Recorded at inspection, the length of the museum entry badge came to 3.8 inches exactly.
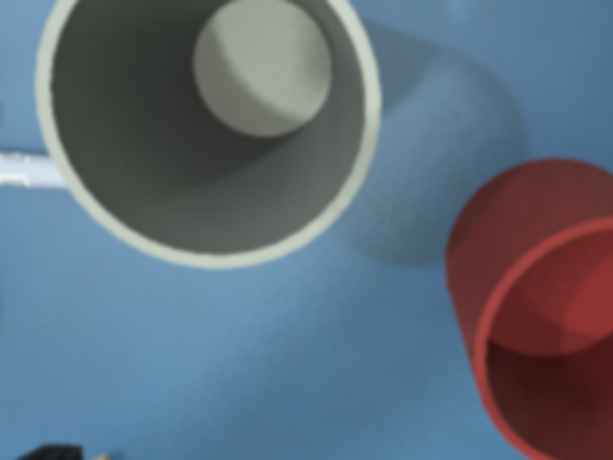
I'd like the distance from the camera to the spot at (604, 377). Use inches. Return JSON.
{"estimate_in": 10.8}
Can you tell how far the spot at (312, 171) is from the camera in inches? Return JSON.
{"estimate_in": 8.8}
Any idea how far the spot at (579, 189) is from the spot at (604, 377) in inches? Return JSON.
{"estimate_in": 3}
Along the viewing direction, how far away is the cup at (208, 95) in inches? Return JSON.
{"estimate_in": 11.2}
